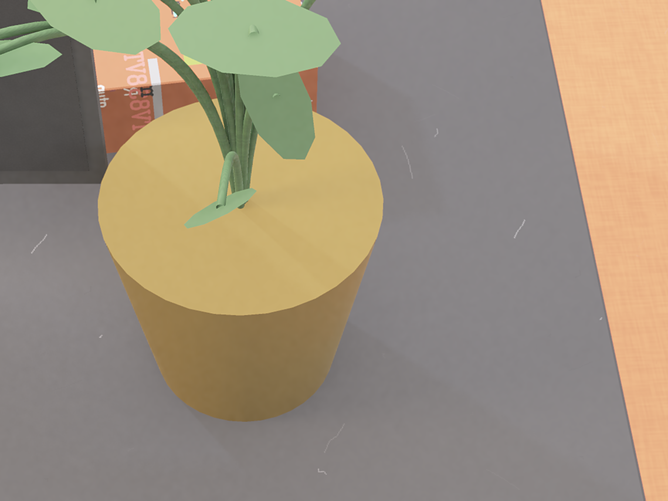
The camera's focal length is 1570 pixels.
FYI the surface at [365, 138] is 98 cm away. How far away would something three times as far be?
294 cm
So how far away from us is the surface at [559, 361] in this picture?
around 88 cm
